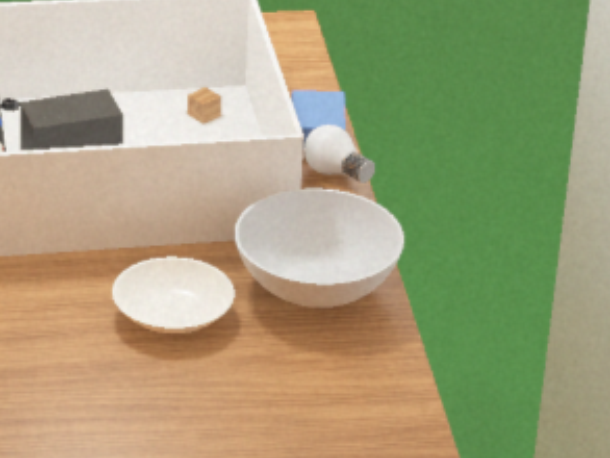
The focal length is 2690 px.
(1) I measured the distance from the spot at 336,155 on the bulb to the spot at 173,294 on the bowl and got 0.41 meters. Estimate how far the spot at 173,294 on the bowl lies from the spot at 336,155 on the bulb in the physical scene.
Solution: 0.41 meters
